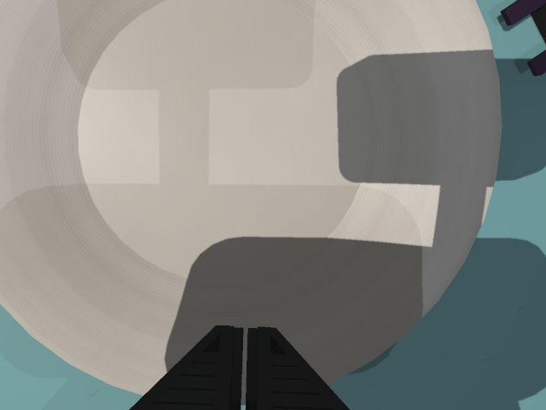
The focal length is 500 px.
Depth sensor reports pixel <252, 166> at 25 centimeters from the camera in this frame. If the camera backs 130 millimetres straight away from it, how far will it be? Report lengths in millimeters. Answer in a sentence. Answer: It works out to 380 millimetres.
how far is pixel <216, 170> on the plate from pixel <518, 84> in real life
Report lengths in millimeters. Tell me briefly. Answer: Straight-line distance, pixel <216, 170> on the plate to pixel <518, 84>: 161 millimetres.
